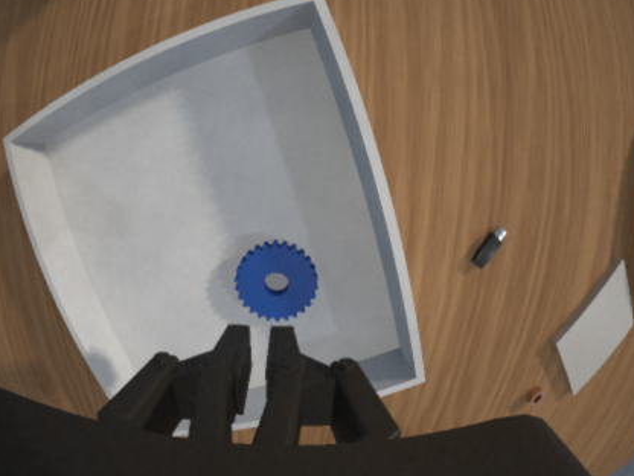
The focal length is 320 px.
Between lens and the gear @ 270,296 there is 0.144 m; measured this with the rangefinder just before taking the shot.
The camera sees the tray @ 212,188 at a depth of 0.138 m.
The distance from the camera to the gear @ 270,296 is 0.144 m.
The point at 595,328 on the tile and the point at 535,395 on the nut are 0.068 m apart.
